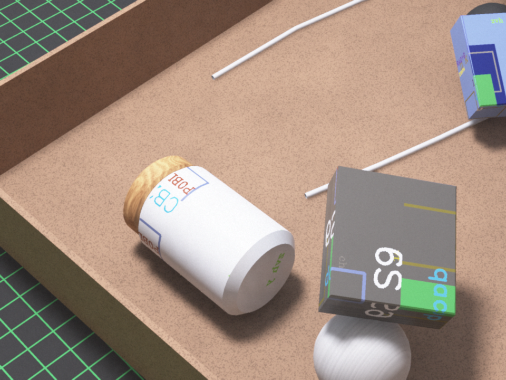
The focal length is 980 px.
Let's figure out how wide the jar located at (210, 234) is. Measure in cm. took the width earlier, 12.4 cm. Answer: 12.4 cm
